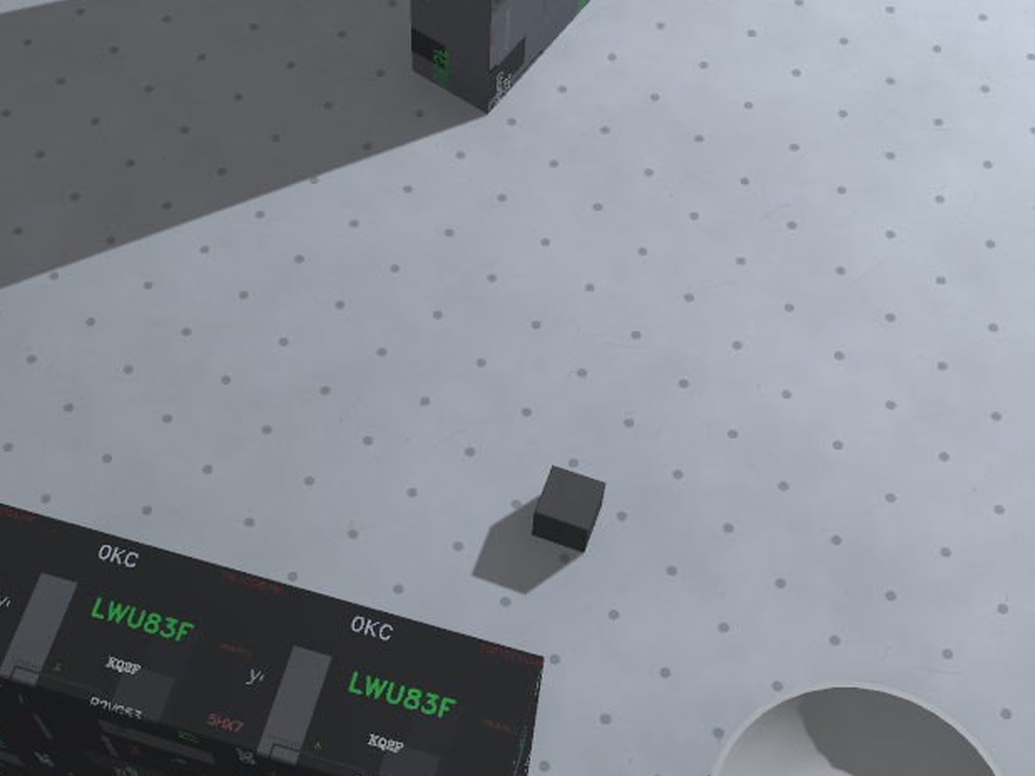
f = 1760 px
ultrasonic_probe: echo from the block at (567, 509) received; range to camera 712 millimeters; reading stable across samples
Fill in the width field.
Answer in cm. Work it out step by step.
Distance ≈ 71.2 cm (given)
Opposite edges: (541, 498), (596, 518)
Size in pixels = √((596 - 541)² + (518 - 498)²) = 59 px
Physical size = distance × size in pixels / focal length = 71.2 × 59 / 1760 = 2.4 cm
